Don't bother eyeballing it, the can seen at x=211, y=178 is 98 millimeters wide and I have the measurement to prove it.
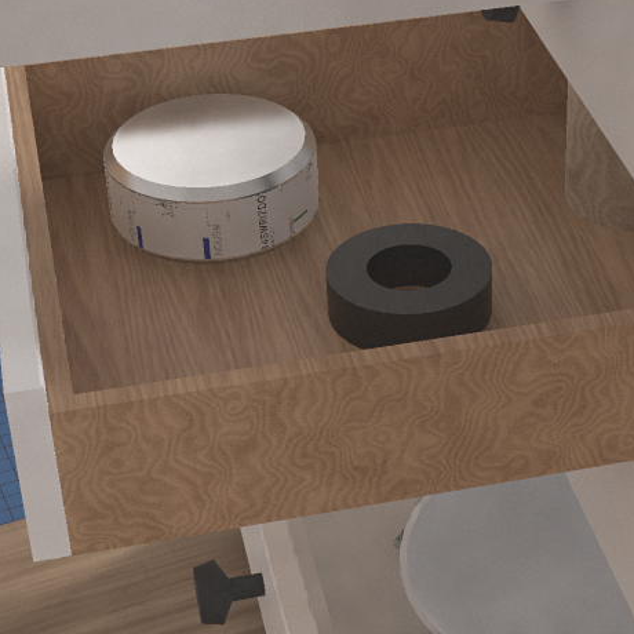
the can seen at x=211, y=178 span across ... 98 millimeters.
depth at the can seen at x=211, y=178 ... 878 millimeters.
